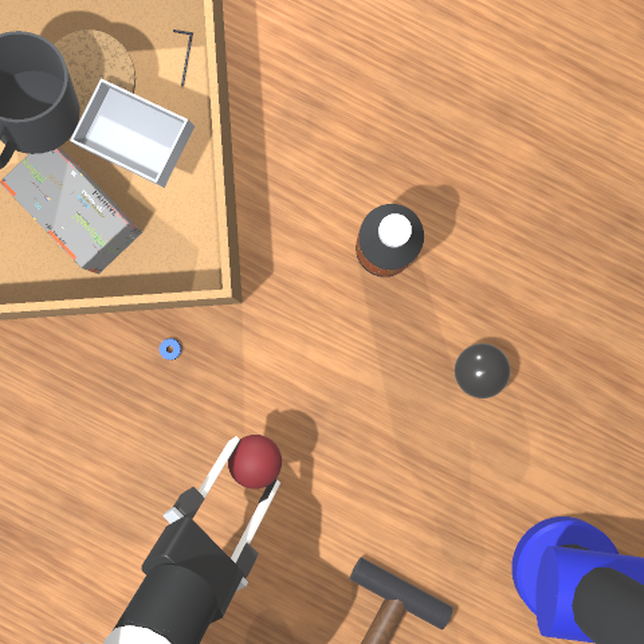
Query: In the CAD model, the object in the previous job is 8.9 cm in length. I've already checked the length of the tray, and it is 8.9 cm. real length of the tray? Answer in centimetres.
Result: 8.9 cm
